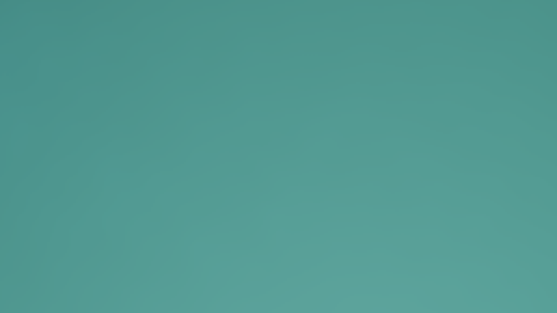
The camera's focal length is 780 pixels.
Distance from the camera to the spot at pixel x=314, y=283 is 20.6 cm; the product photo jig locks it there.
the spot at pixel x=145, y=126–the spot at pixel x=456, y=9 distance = 8 cm
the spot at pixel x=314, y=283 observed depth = 20.6 cm
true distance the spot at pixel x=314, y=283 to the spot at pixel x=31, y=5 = 9.4 cm
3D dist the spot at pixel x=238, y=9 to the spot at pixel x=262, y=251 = 6.1 cm
